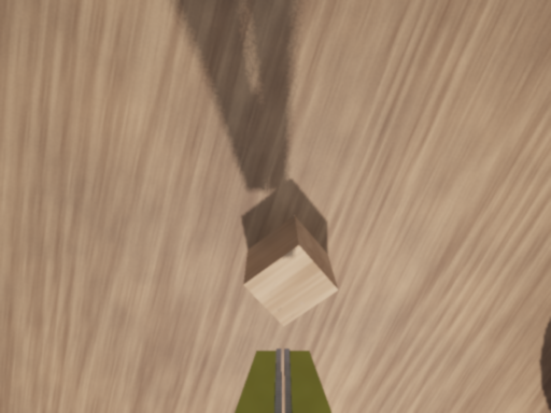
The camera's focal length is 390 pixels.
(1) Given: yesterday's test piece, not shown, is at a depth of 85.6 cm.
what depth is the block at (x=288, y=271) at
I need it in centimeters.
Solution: 15.8 cm
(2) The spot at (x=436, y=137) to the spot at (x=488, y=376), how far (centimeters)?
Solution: 14.4 cm
